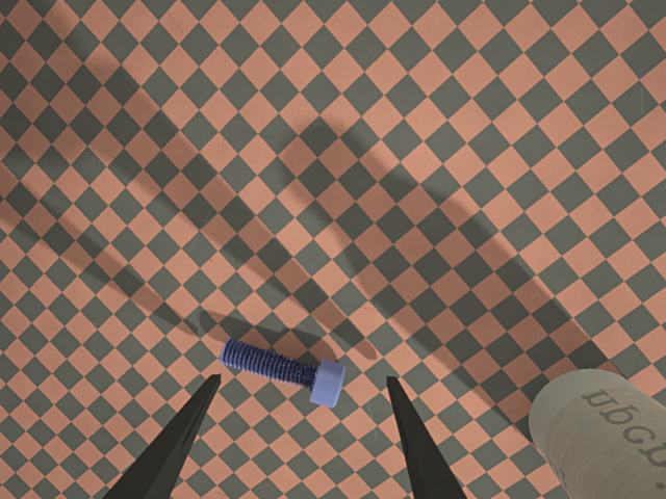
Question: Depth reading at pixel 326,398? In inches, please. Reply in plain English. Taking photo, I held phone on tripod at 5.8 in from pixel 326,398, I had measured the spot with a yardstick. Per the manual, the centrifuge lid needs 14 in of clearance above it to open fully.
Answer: Based on your figure, 5.8 in.

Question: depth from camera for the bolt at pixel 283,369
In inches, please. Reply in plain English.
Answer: Depth: 6 in.

